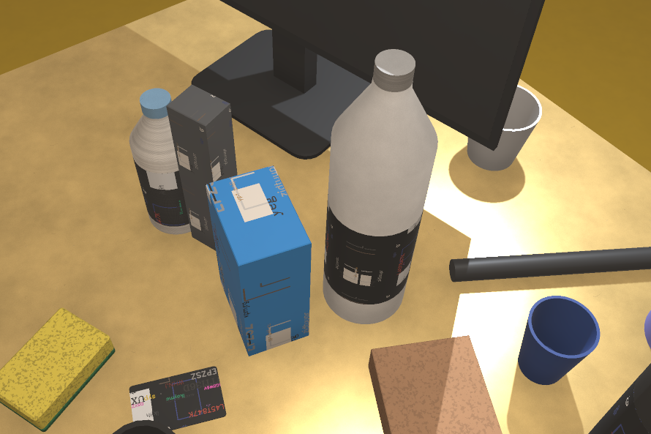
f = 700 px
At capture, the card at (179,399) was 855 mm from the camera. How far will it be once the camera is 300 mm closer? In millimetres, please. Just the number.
555
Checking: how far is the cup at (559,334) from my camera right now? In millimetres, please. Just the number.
889
